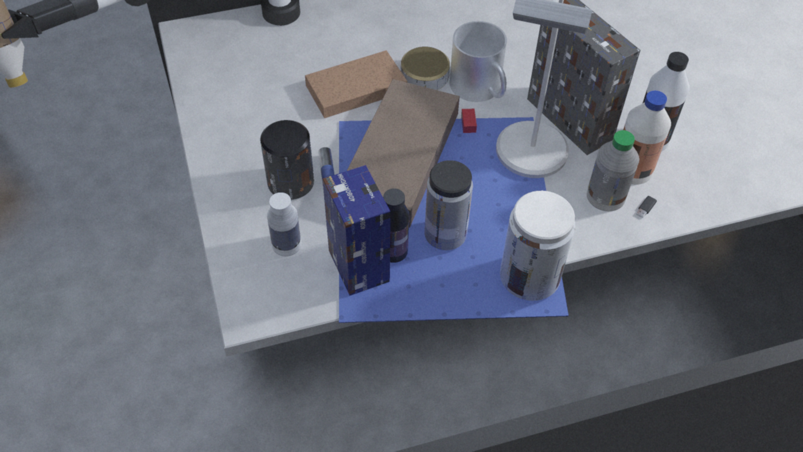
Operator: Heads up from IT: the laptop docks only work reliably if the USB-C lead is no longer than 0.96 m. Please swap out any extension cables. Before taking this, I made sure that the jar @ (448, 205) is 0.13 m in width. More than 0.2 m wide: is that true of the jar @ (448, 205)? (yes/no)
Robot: No.
